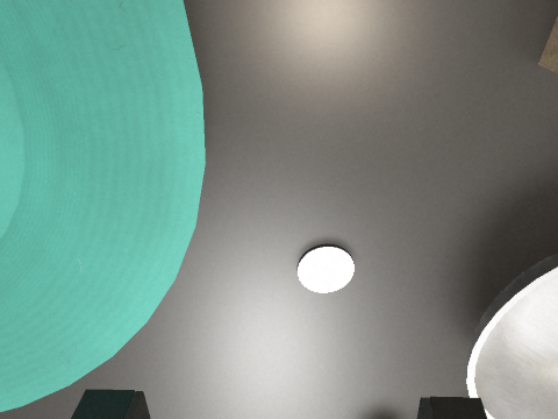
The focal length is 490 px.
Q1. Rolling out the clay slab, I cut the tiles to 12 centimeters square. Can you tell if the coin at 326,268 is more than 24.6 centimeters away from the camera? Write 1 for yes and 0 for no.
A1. 0

